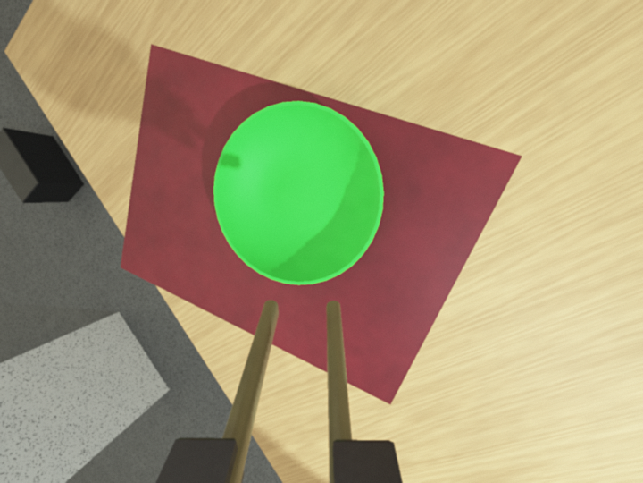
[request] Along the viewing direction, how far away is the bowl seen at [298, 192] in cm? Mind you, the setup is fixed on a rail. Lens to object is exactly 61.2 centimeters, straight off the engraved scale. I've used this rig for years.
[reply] The depth is 61.2 centimeters.
